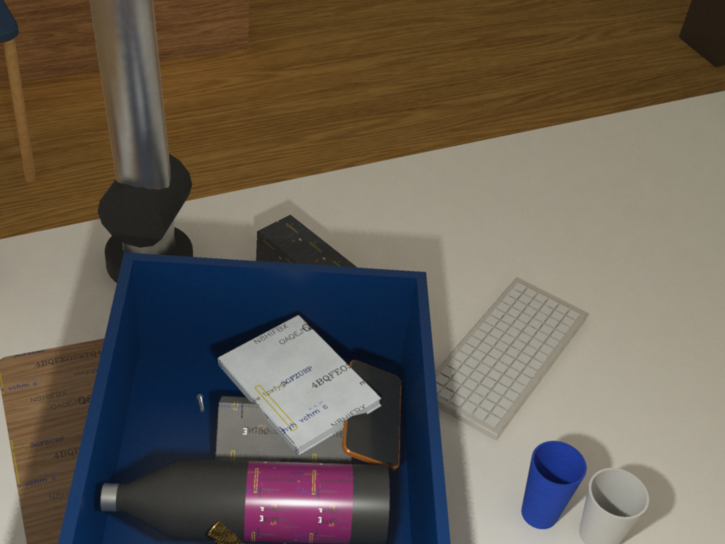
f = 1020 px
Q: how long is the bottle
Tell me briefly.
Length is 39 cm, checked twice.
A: It's 39 cm long.
